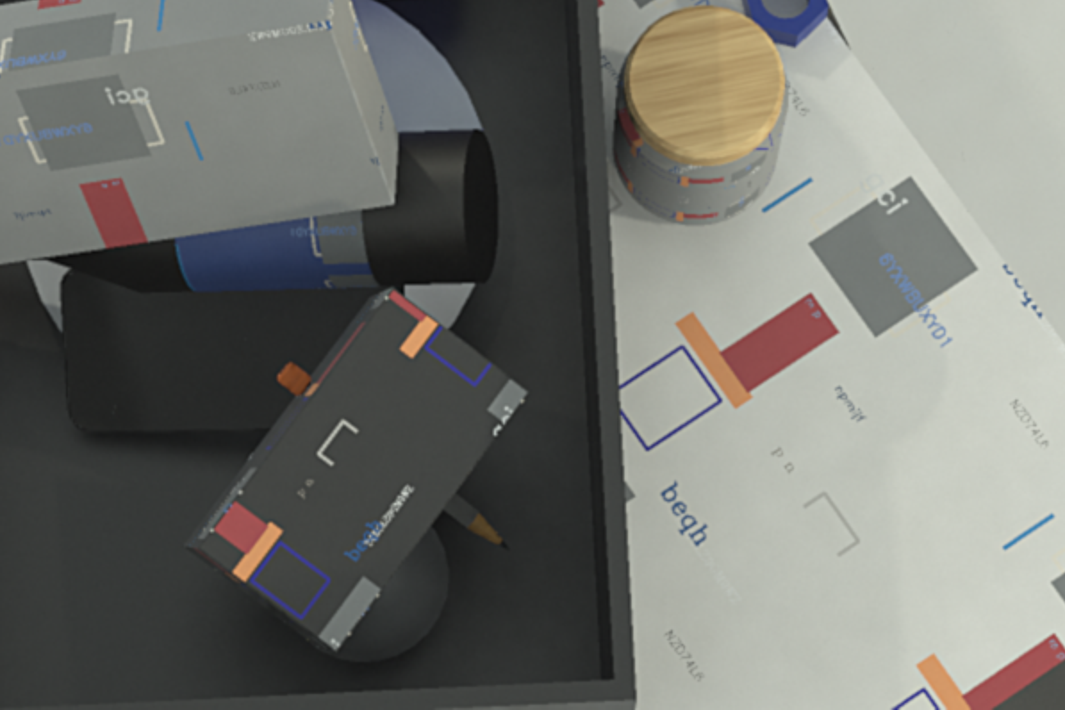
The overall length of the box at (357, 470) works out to 0.12 m.
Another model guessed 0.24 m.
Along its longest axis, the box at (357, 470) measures 0.12 m.
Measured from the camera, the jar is 1.69 m away.
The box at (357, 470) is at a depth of 1.6 m.
